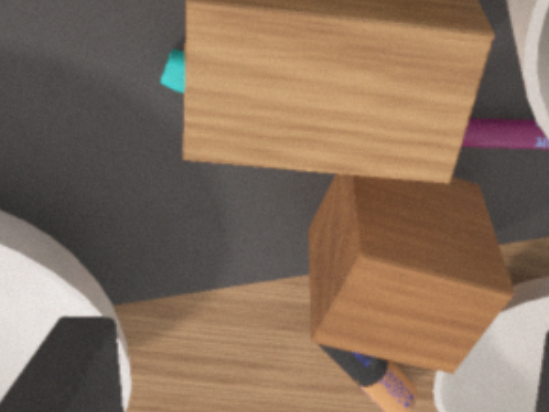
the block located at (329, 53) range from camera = 19.1 cm
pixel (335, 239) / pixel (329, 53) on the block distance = 10.1 cm
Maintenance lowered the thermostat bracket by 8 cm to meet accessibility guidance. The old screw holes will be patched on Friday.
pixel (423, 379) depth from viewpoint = 39 cm
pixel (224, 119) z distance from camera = 20.6 cm
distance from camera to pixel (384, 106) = 20.1 cm
